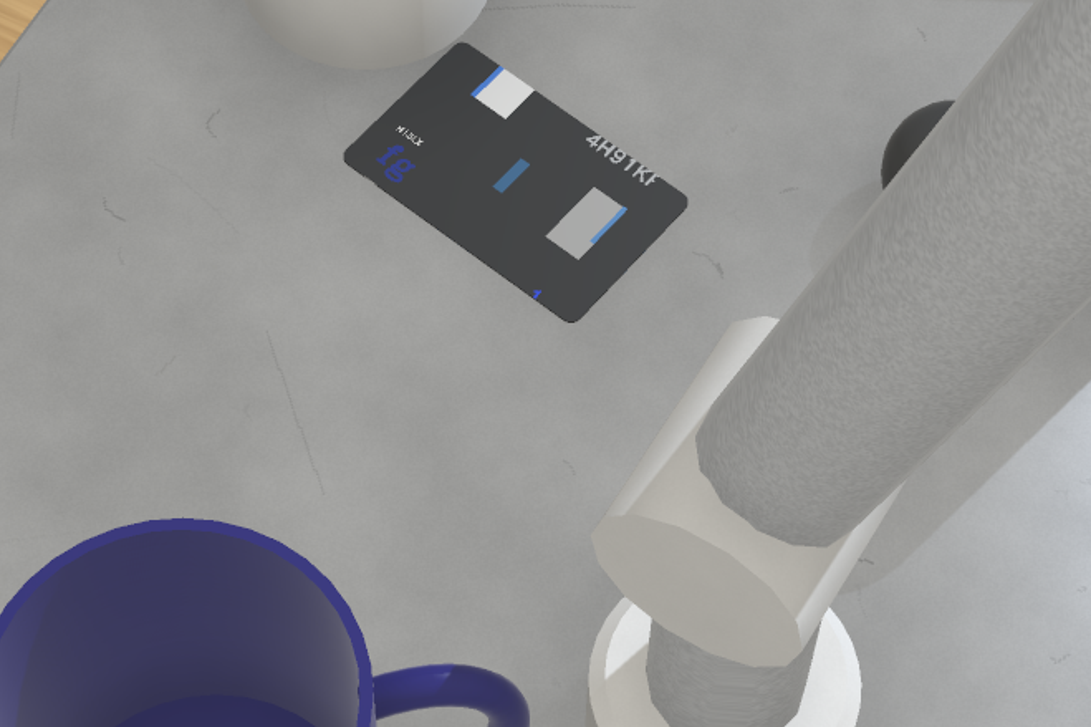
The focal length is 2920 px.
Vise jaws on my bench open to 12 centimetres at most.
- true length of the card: 8.5 centimetres
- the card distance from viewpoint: 83 centimetres
